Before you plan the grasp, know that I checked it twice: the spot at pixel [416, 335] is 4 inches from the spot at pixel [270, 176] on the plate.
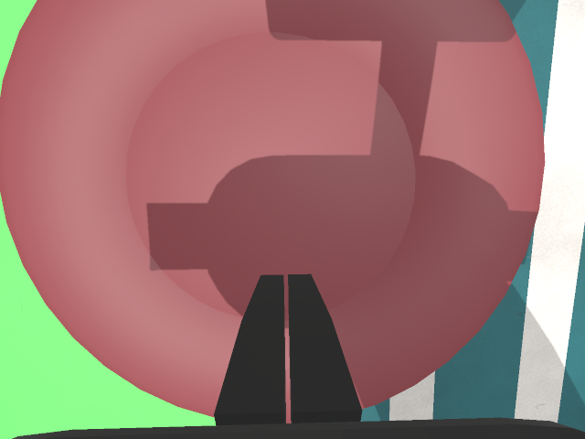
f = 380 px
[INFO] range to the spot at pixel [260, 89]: 7 inches
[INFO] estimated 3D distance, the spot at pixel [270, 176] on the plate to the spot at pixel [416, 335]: 4 inches
